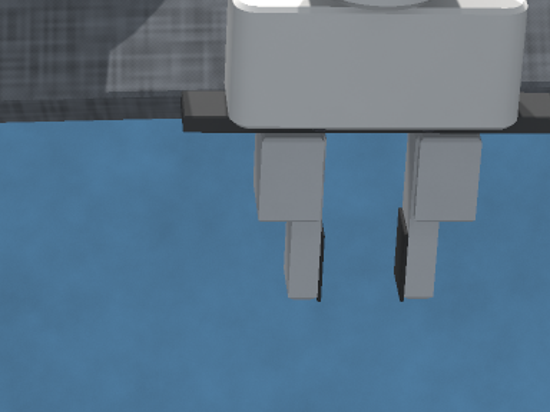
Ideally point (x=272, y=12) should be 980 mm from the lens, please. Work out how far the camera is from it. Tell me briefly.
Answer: The z-distance from the camera to point (x=272, y=12) is 858 mm.
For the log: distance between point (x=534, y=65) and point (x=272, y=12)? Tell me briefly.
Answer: Point (x=534, y=65) and point (x=272, y=12) are 381 mm apart.
